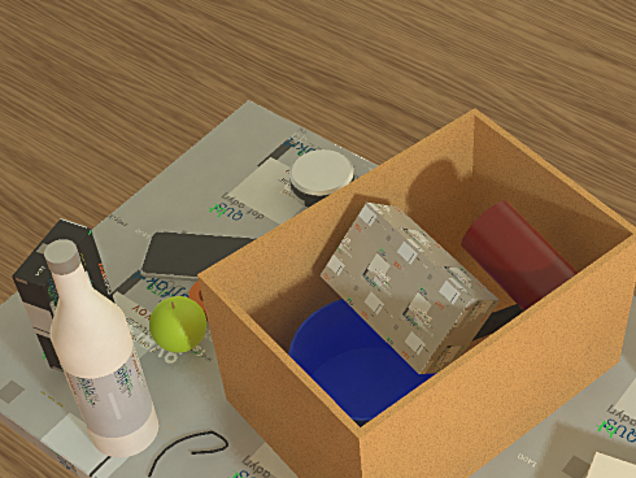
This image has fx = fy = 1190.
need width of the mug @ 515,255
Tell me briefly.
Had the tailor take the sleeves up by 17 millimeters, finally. The width of the mug @ 515,255 is 67 millimeters.
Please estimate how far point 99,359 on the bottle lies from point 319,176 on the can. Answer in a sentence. The segment joining point 99,359 on the bottle and point 319,176 on the can has a length of 468 millimeters.
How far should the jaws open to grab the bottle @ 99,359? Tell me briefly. The bottle @ 99,359 measures 74 millimeters across.
